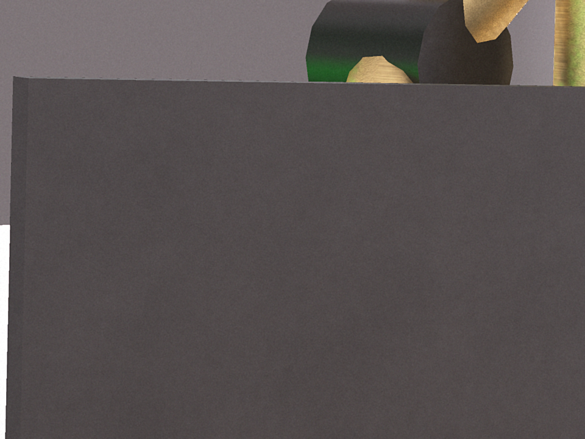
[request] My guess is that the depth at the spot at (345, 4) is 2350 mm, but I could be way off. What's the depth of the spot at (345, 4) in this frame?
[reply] 1509 mm
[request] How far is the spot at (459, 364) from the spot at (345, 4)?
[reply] 453 mm
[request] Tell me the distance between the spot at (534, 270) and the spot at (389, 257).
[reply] 98 mm
